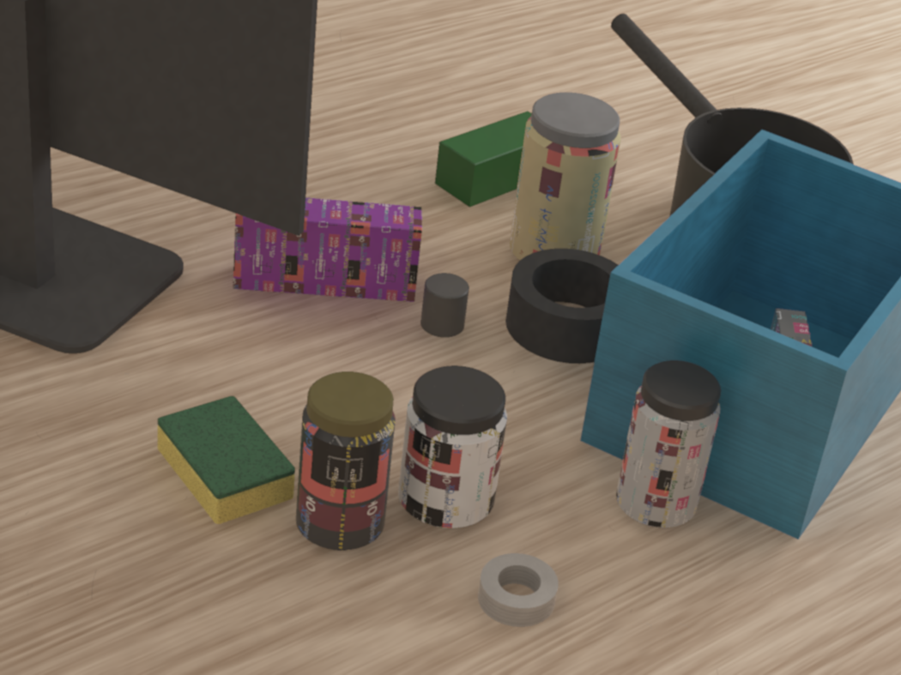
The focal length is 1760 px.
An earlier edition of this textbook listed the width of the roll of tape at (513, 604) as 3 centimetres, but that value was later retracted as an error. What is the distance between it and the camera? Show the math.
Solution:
Real size: about 5.6 cm
Opposite edges: (480, 583), (555, 596)
Size in pixels = sqrt((555 - 480)^2 + (596 - 583)^2) = 76 px
Distance = focal length * real size / size in pixels = 1760 * 5.6 / 76 = 129.7 cm
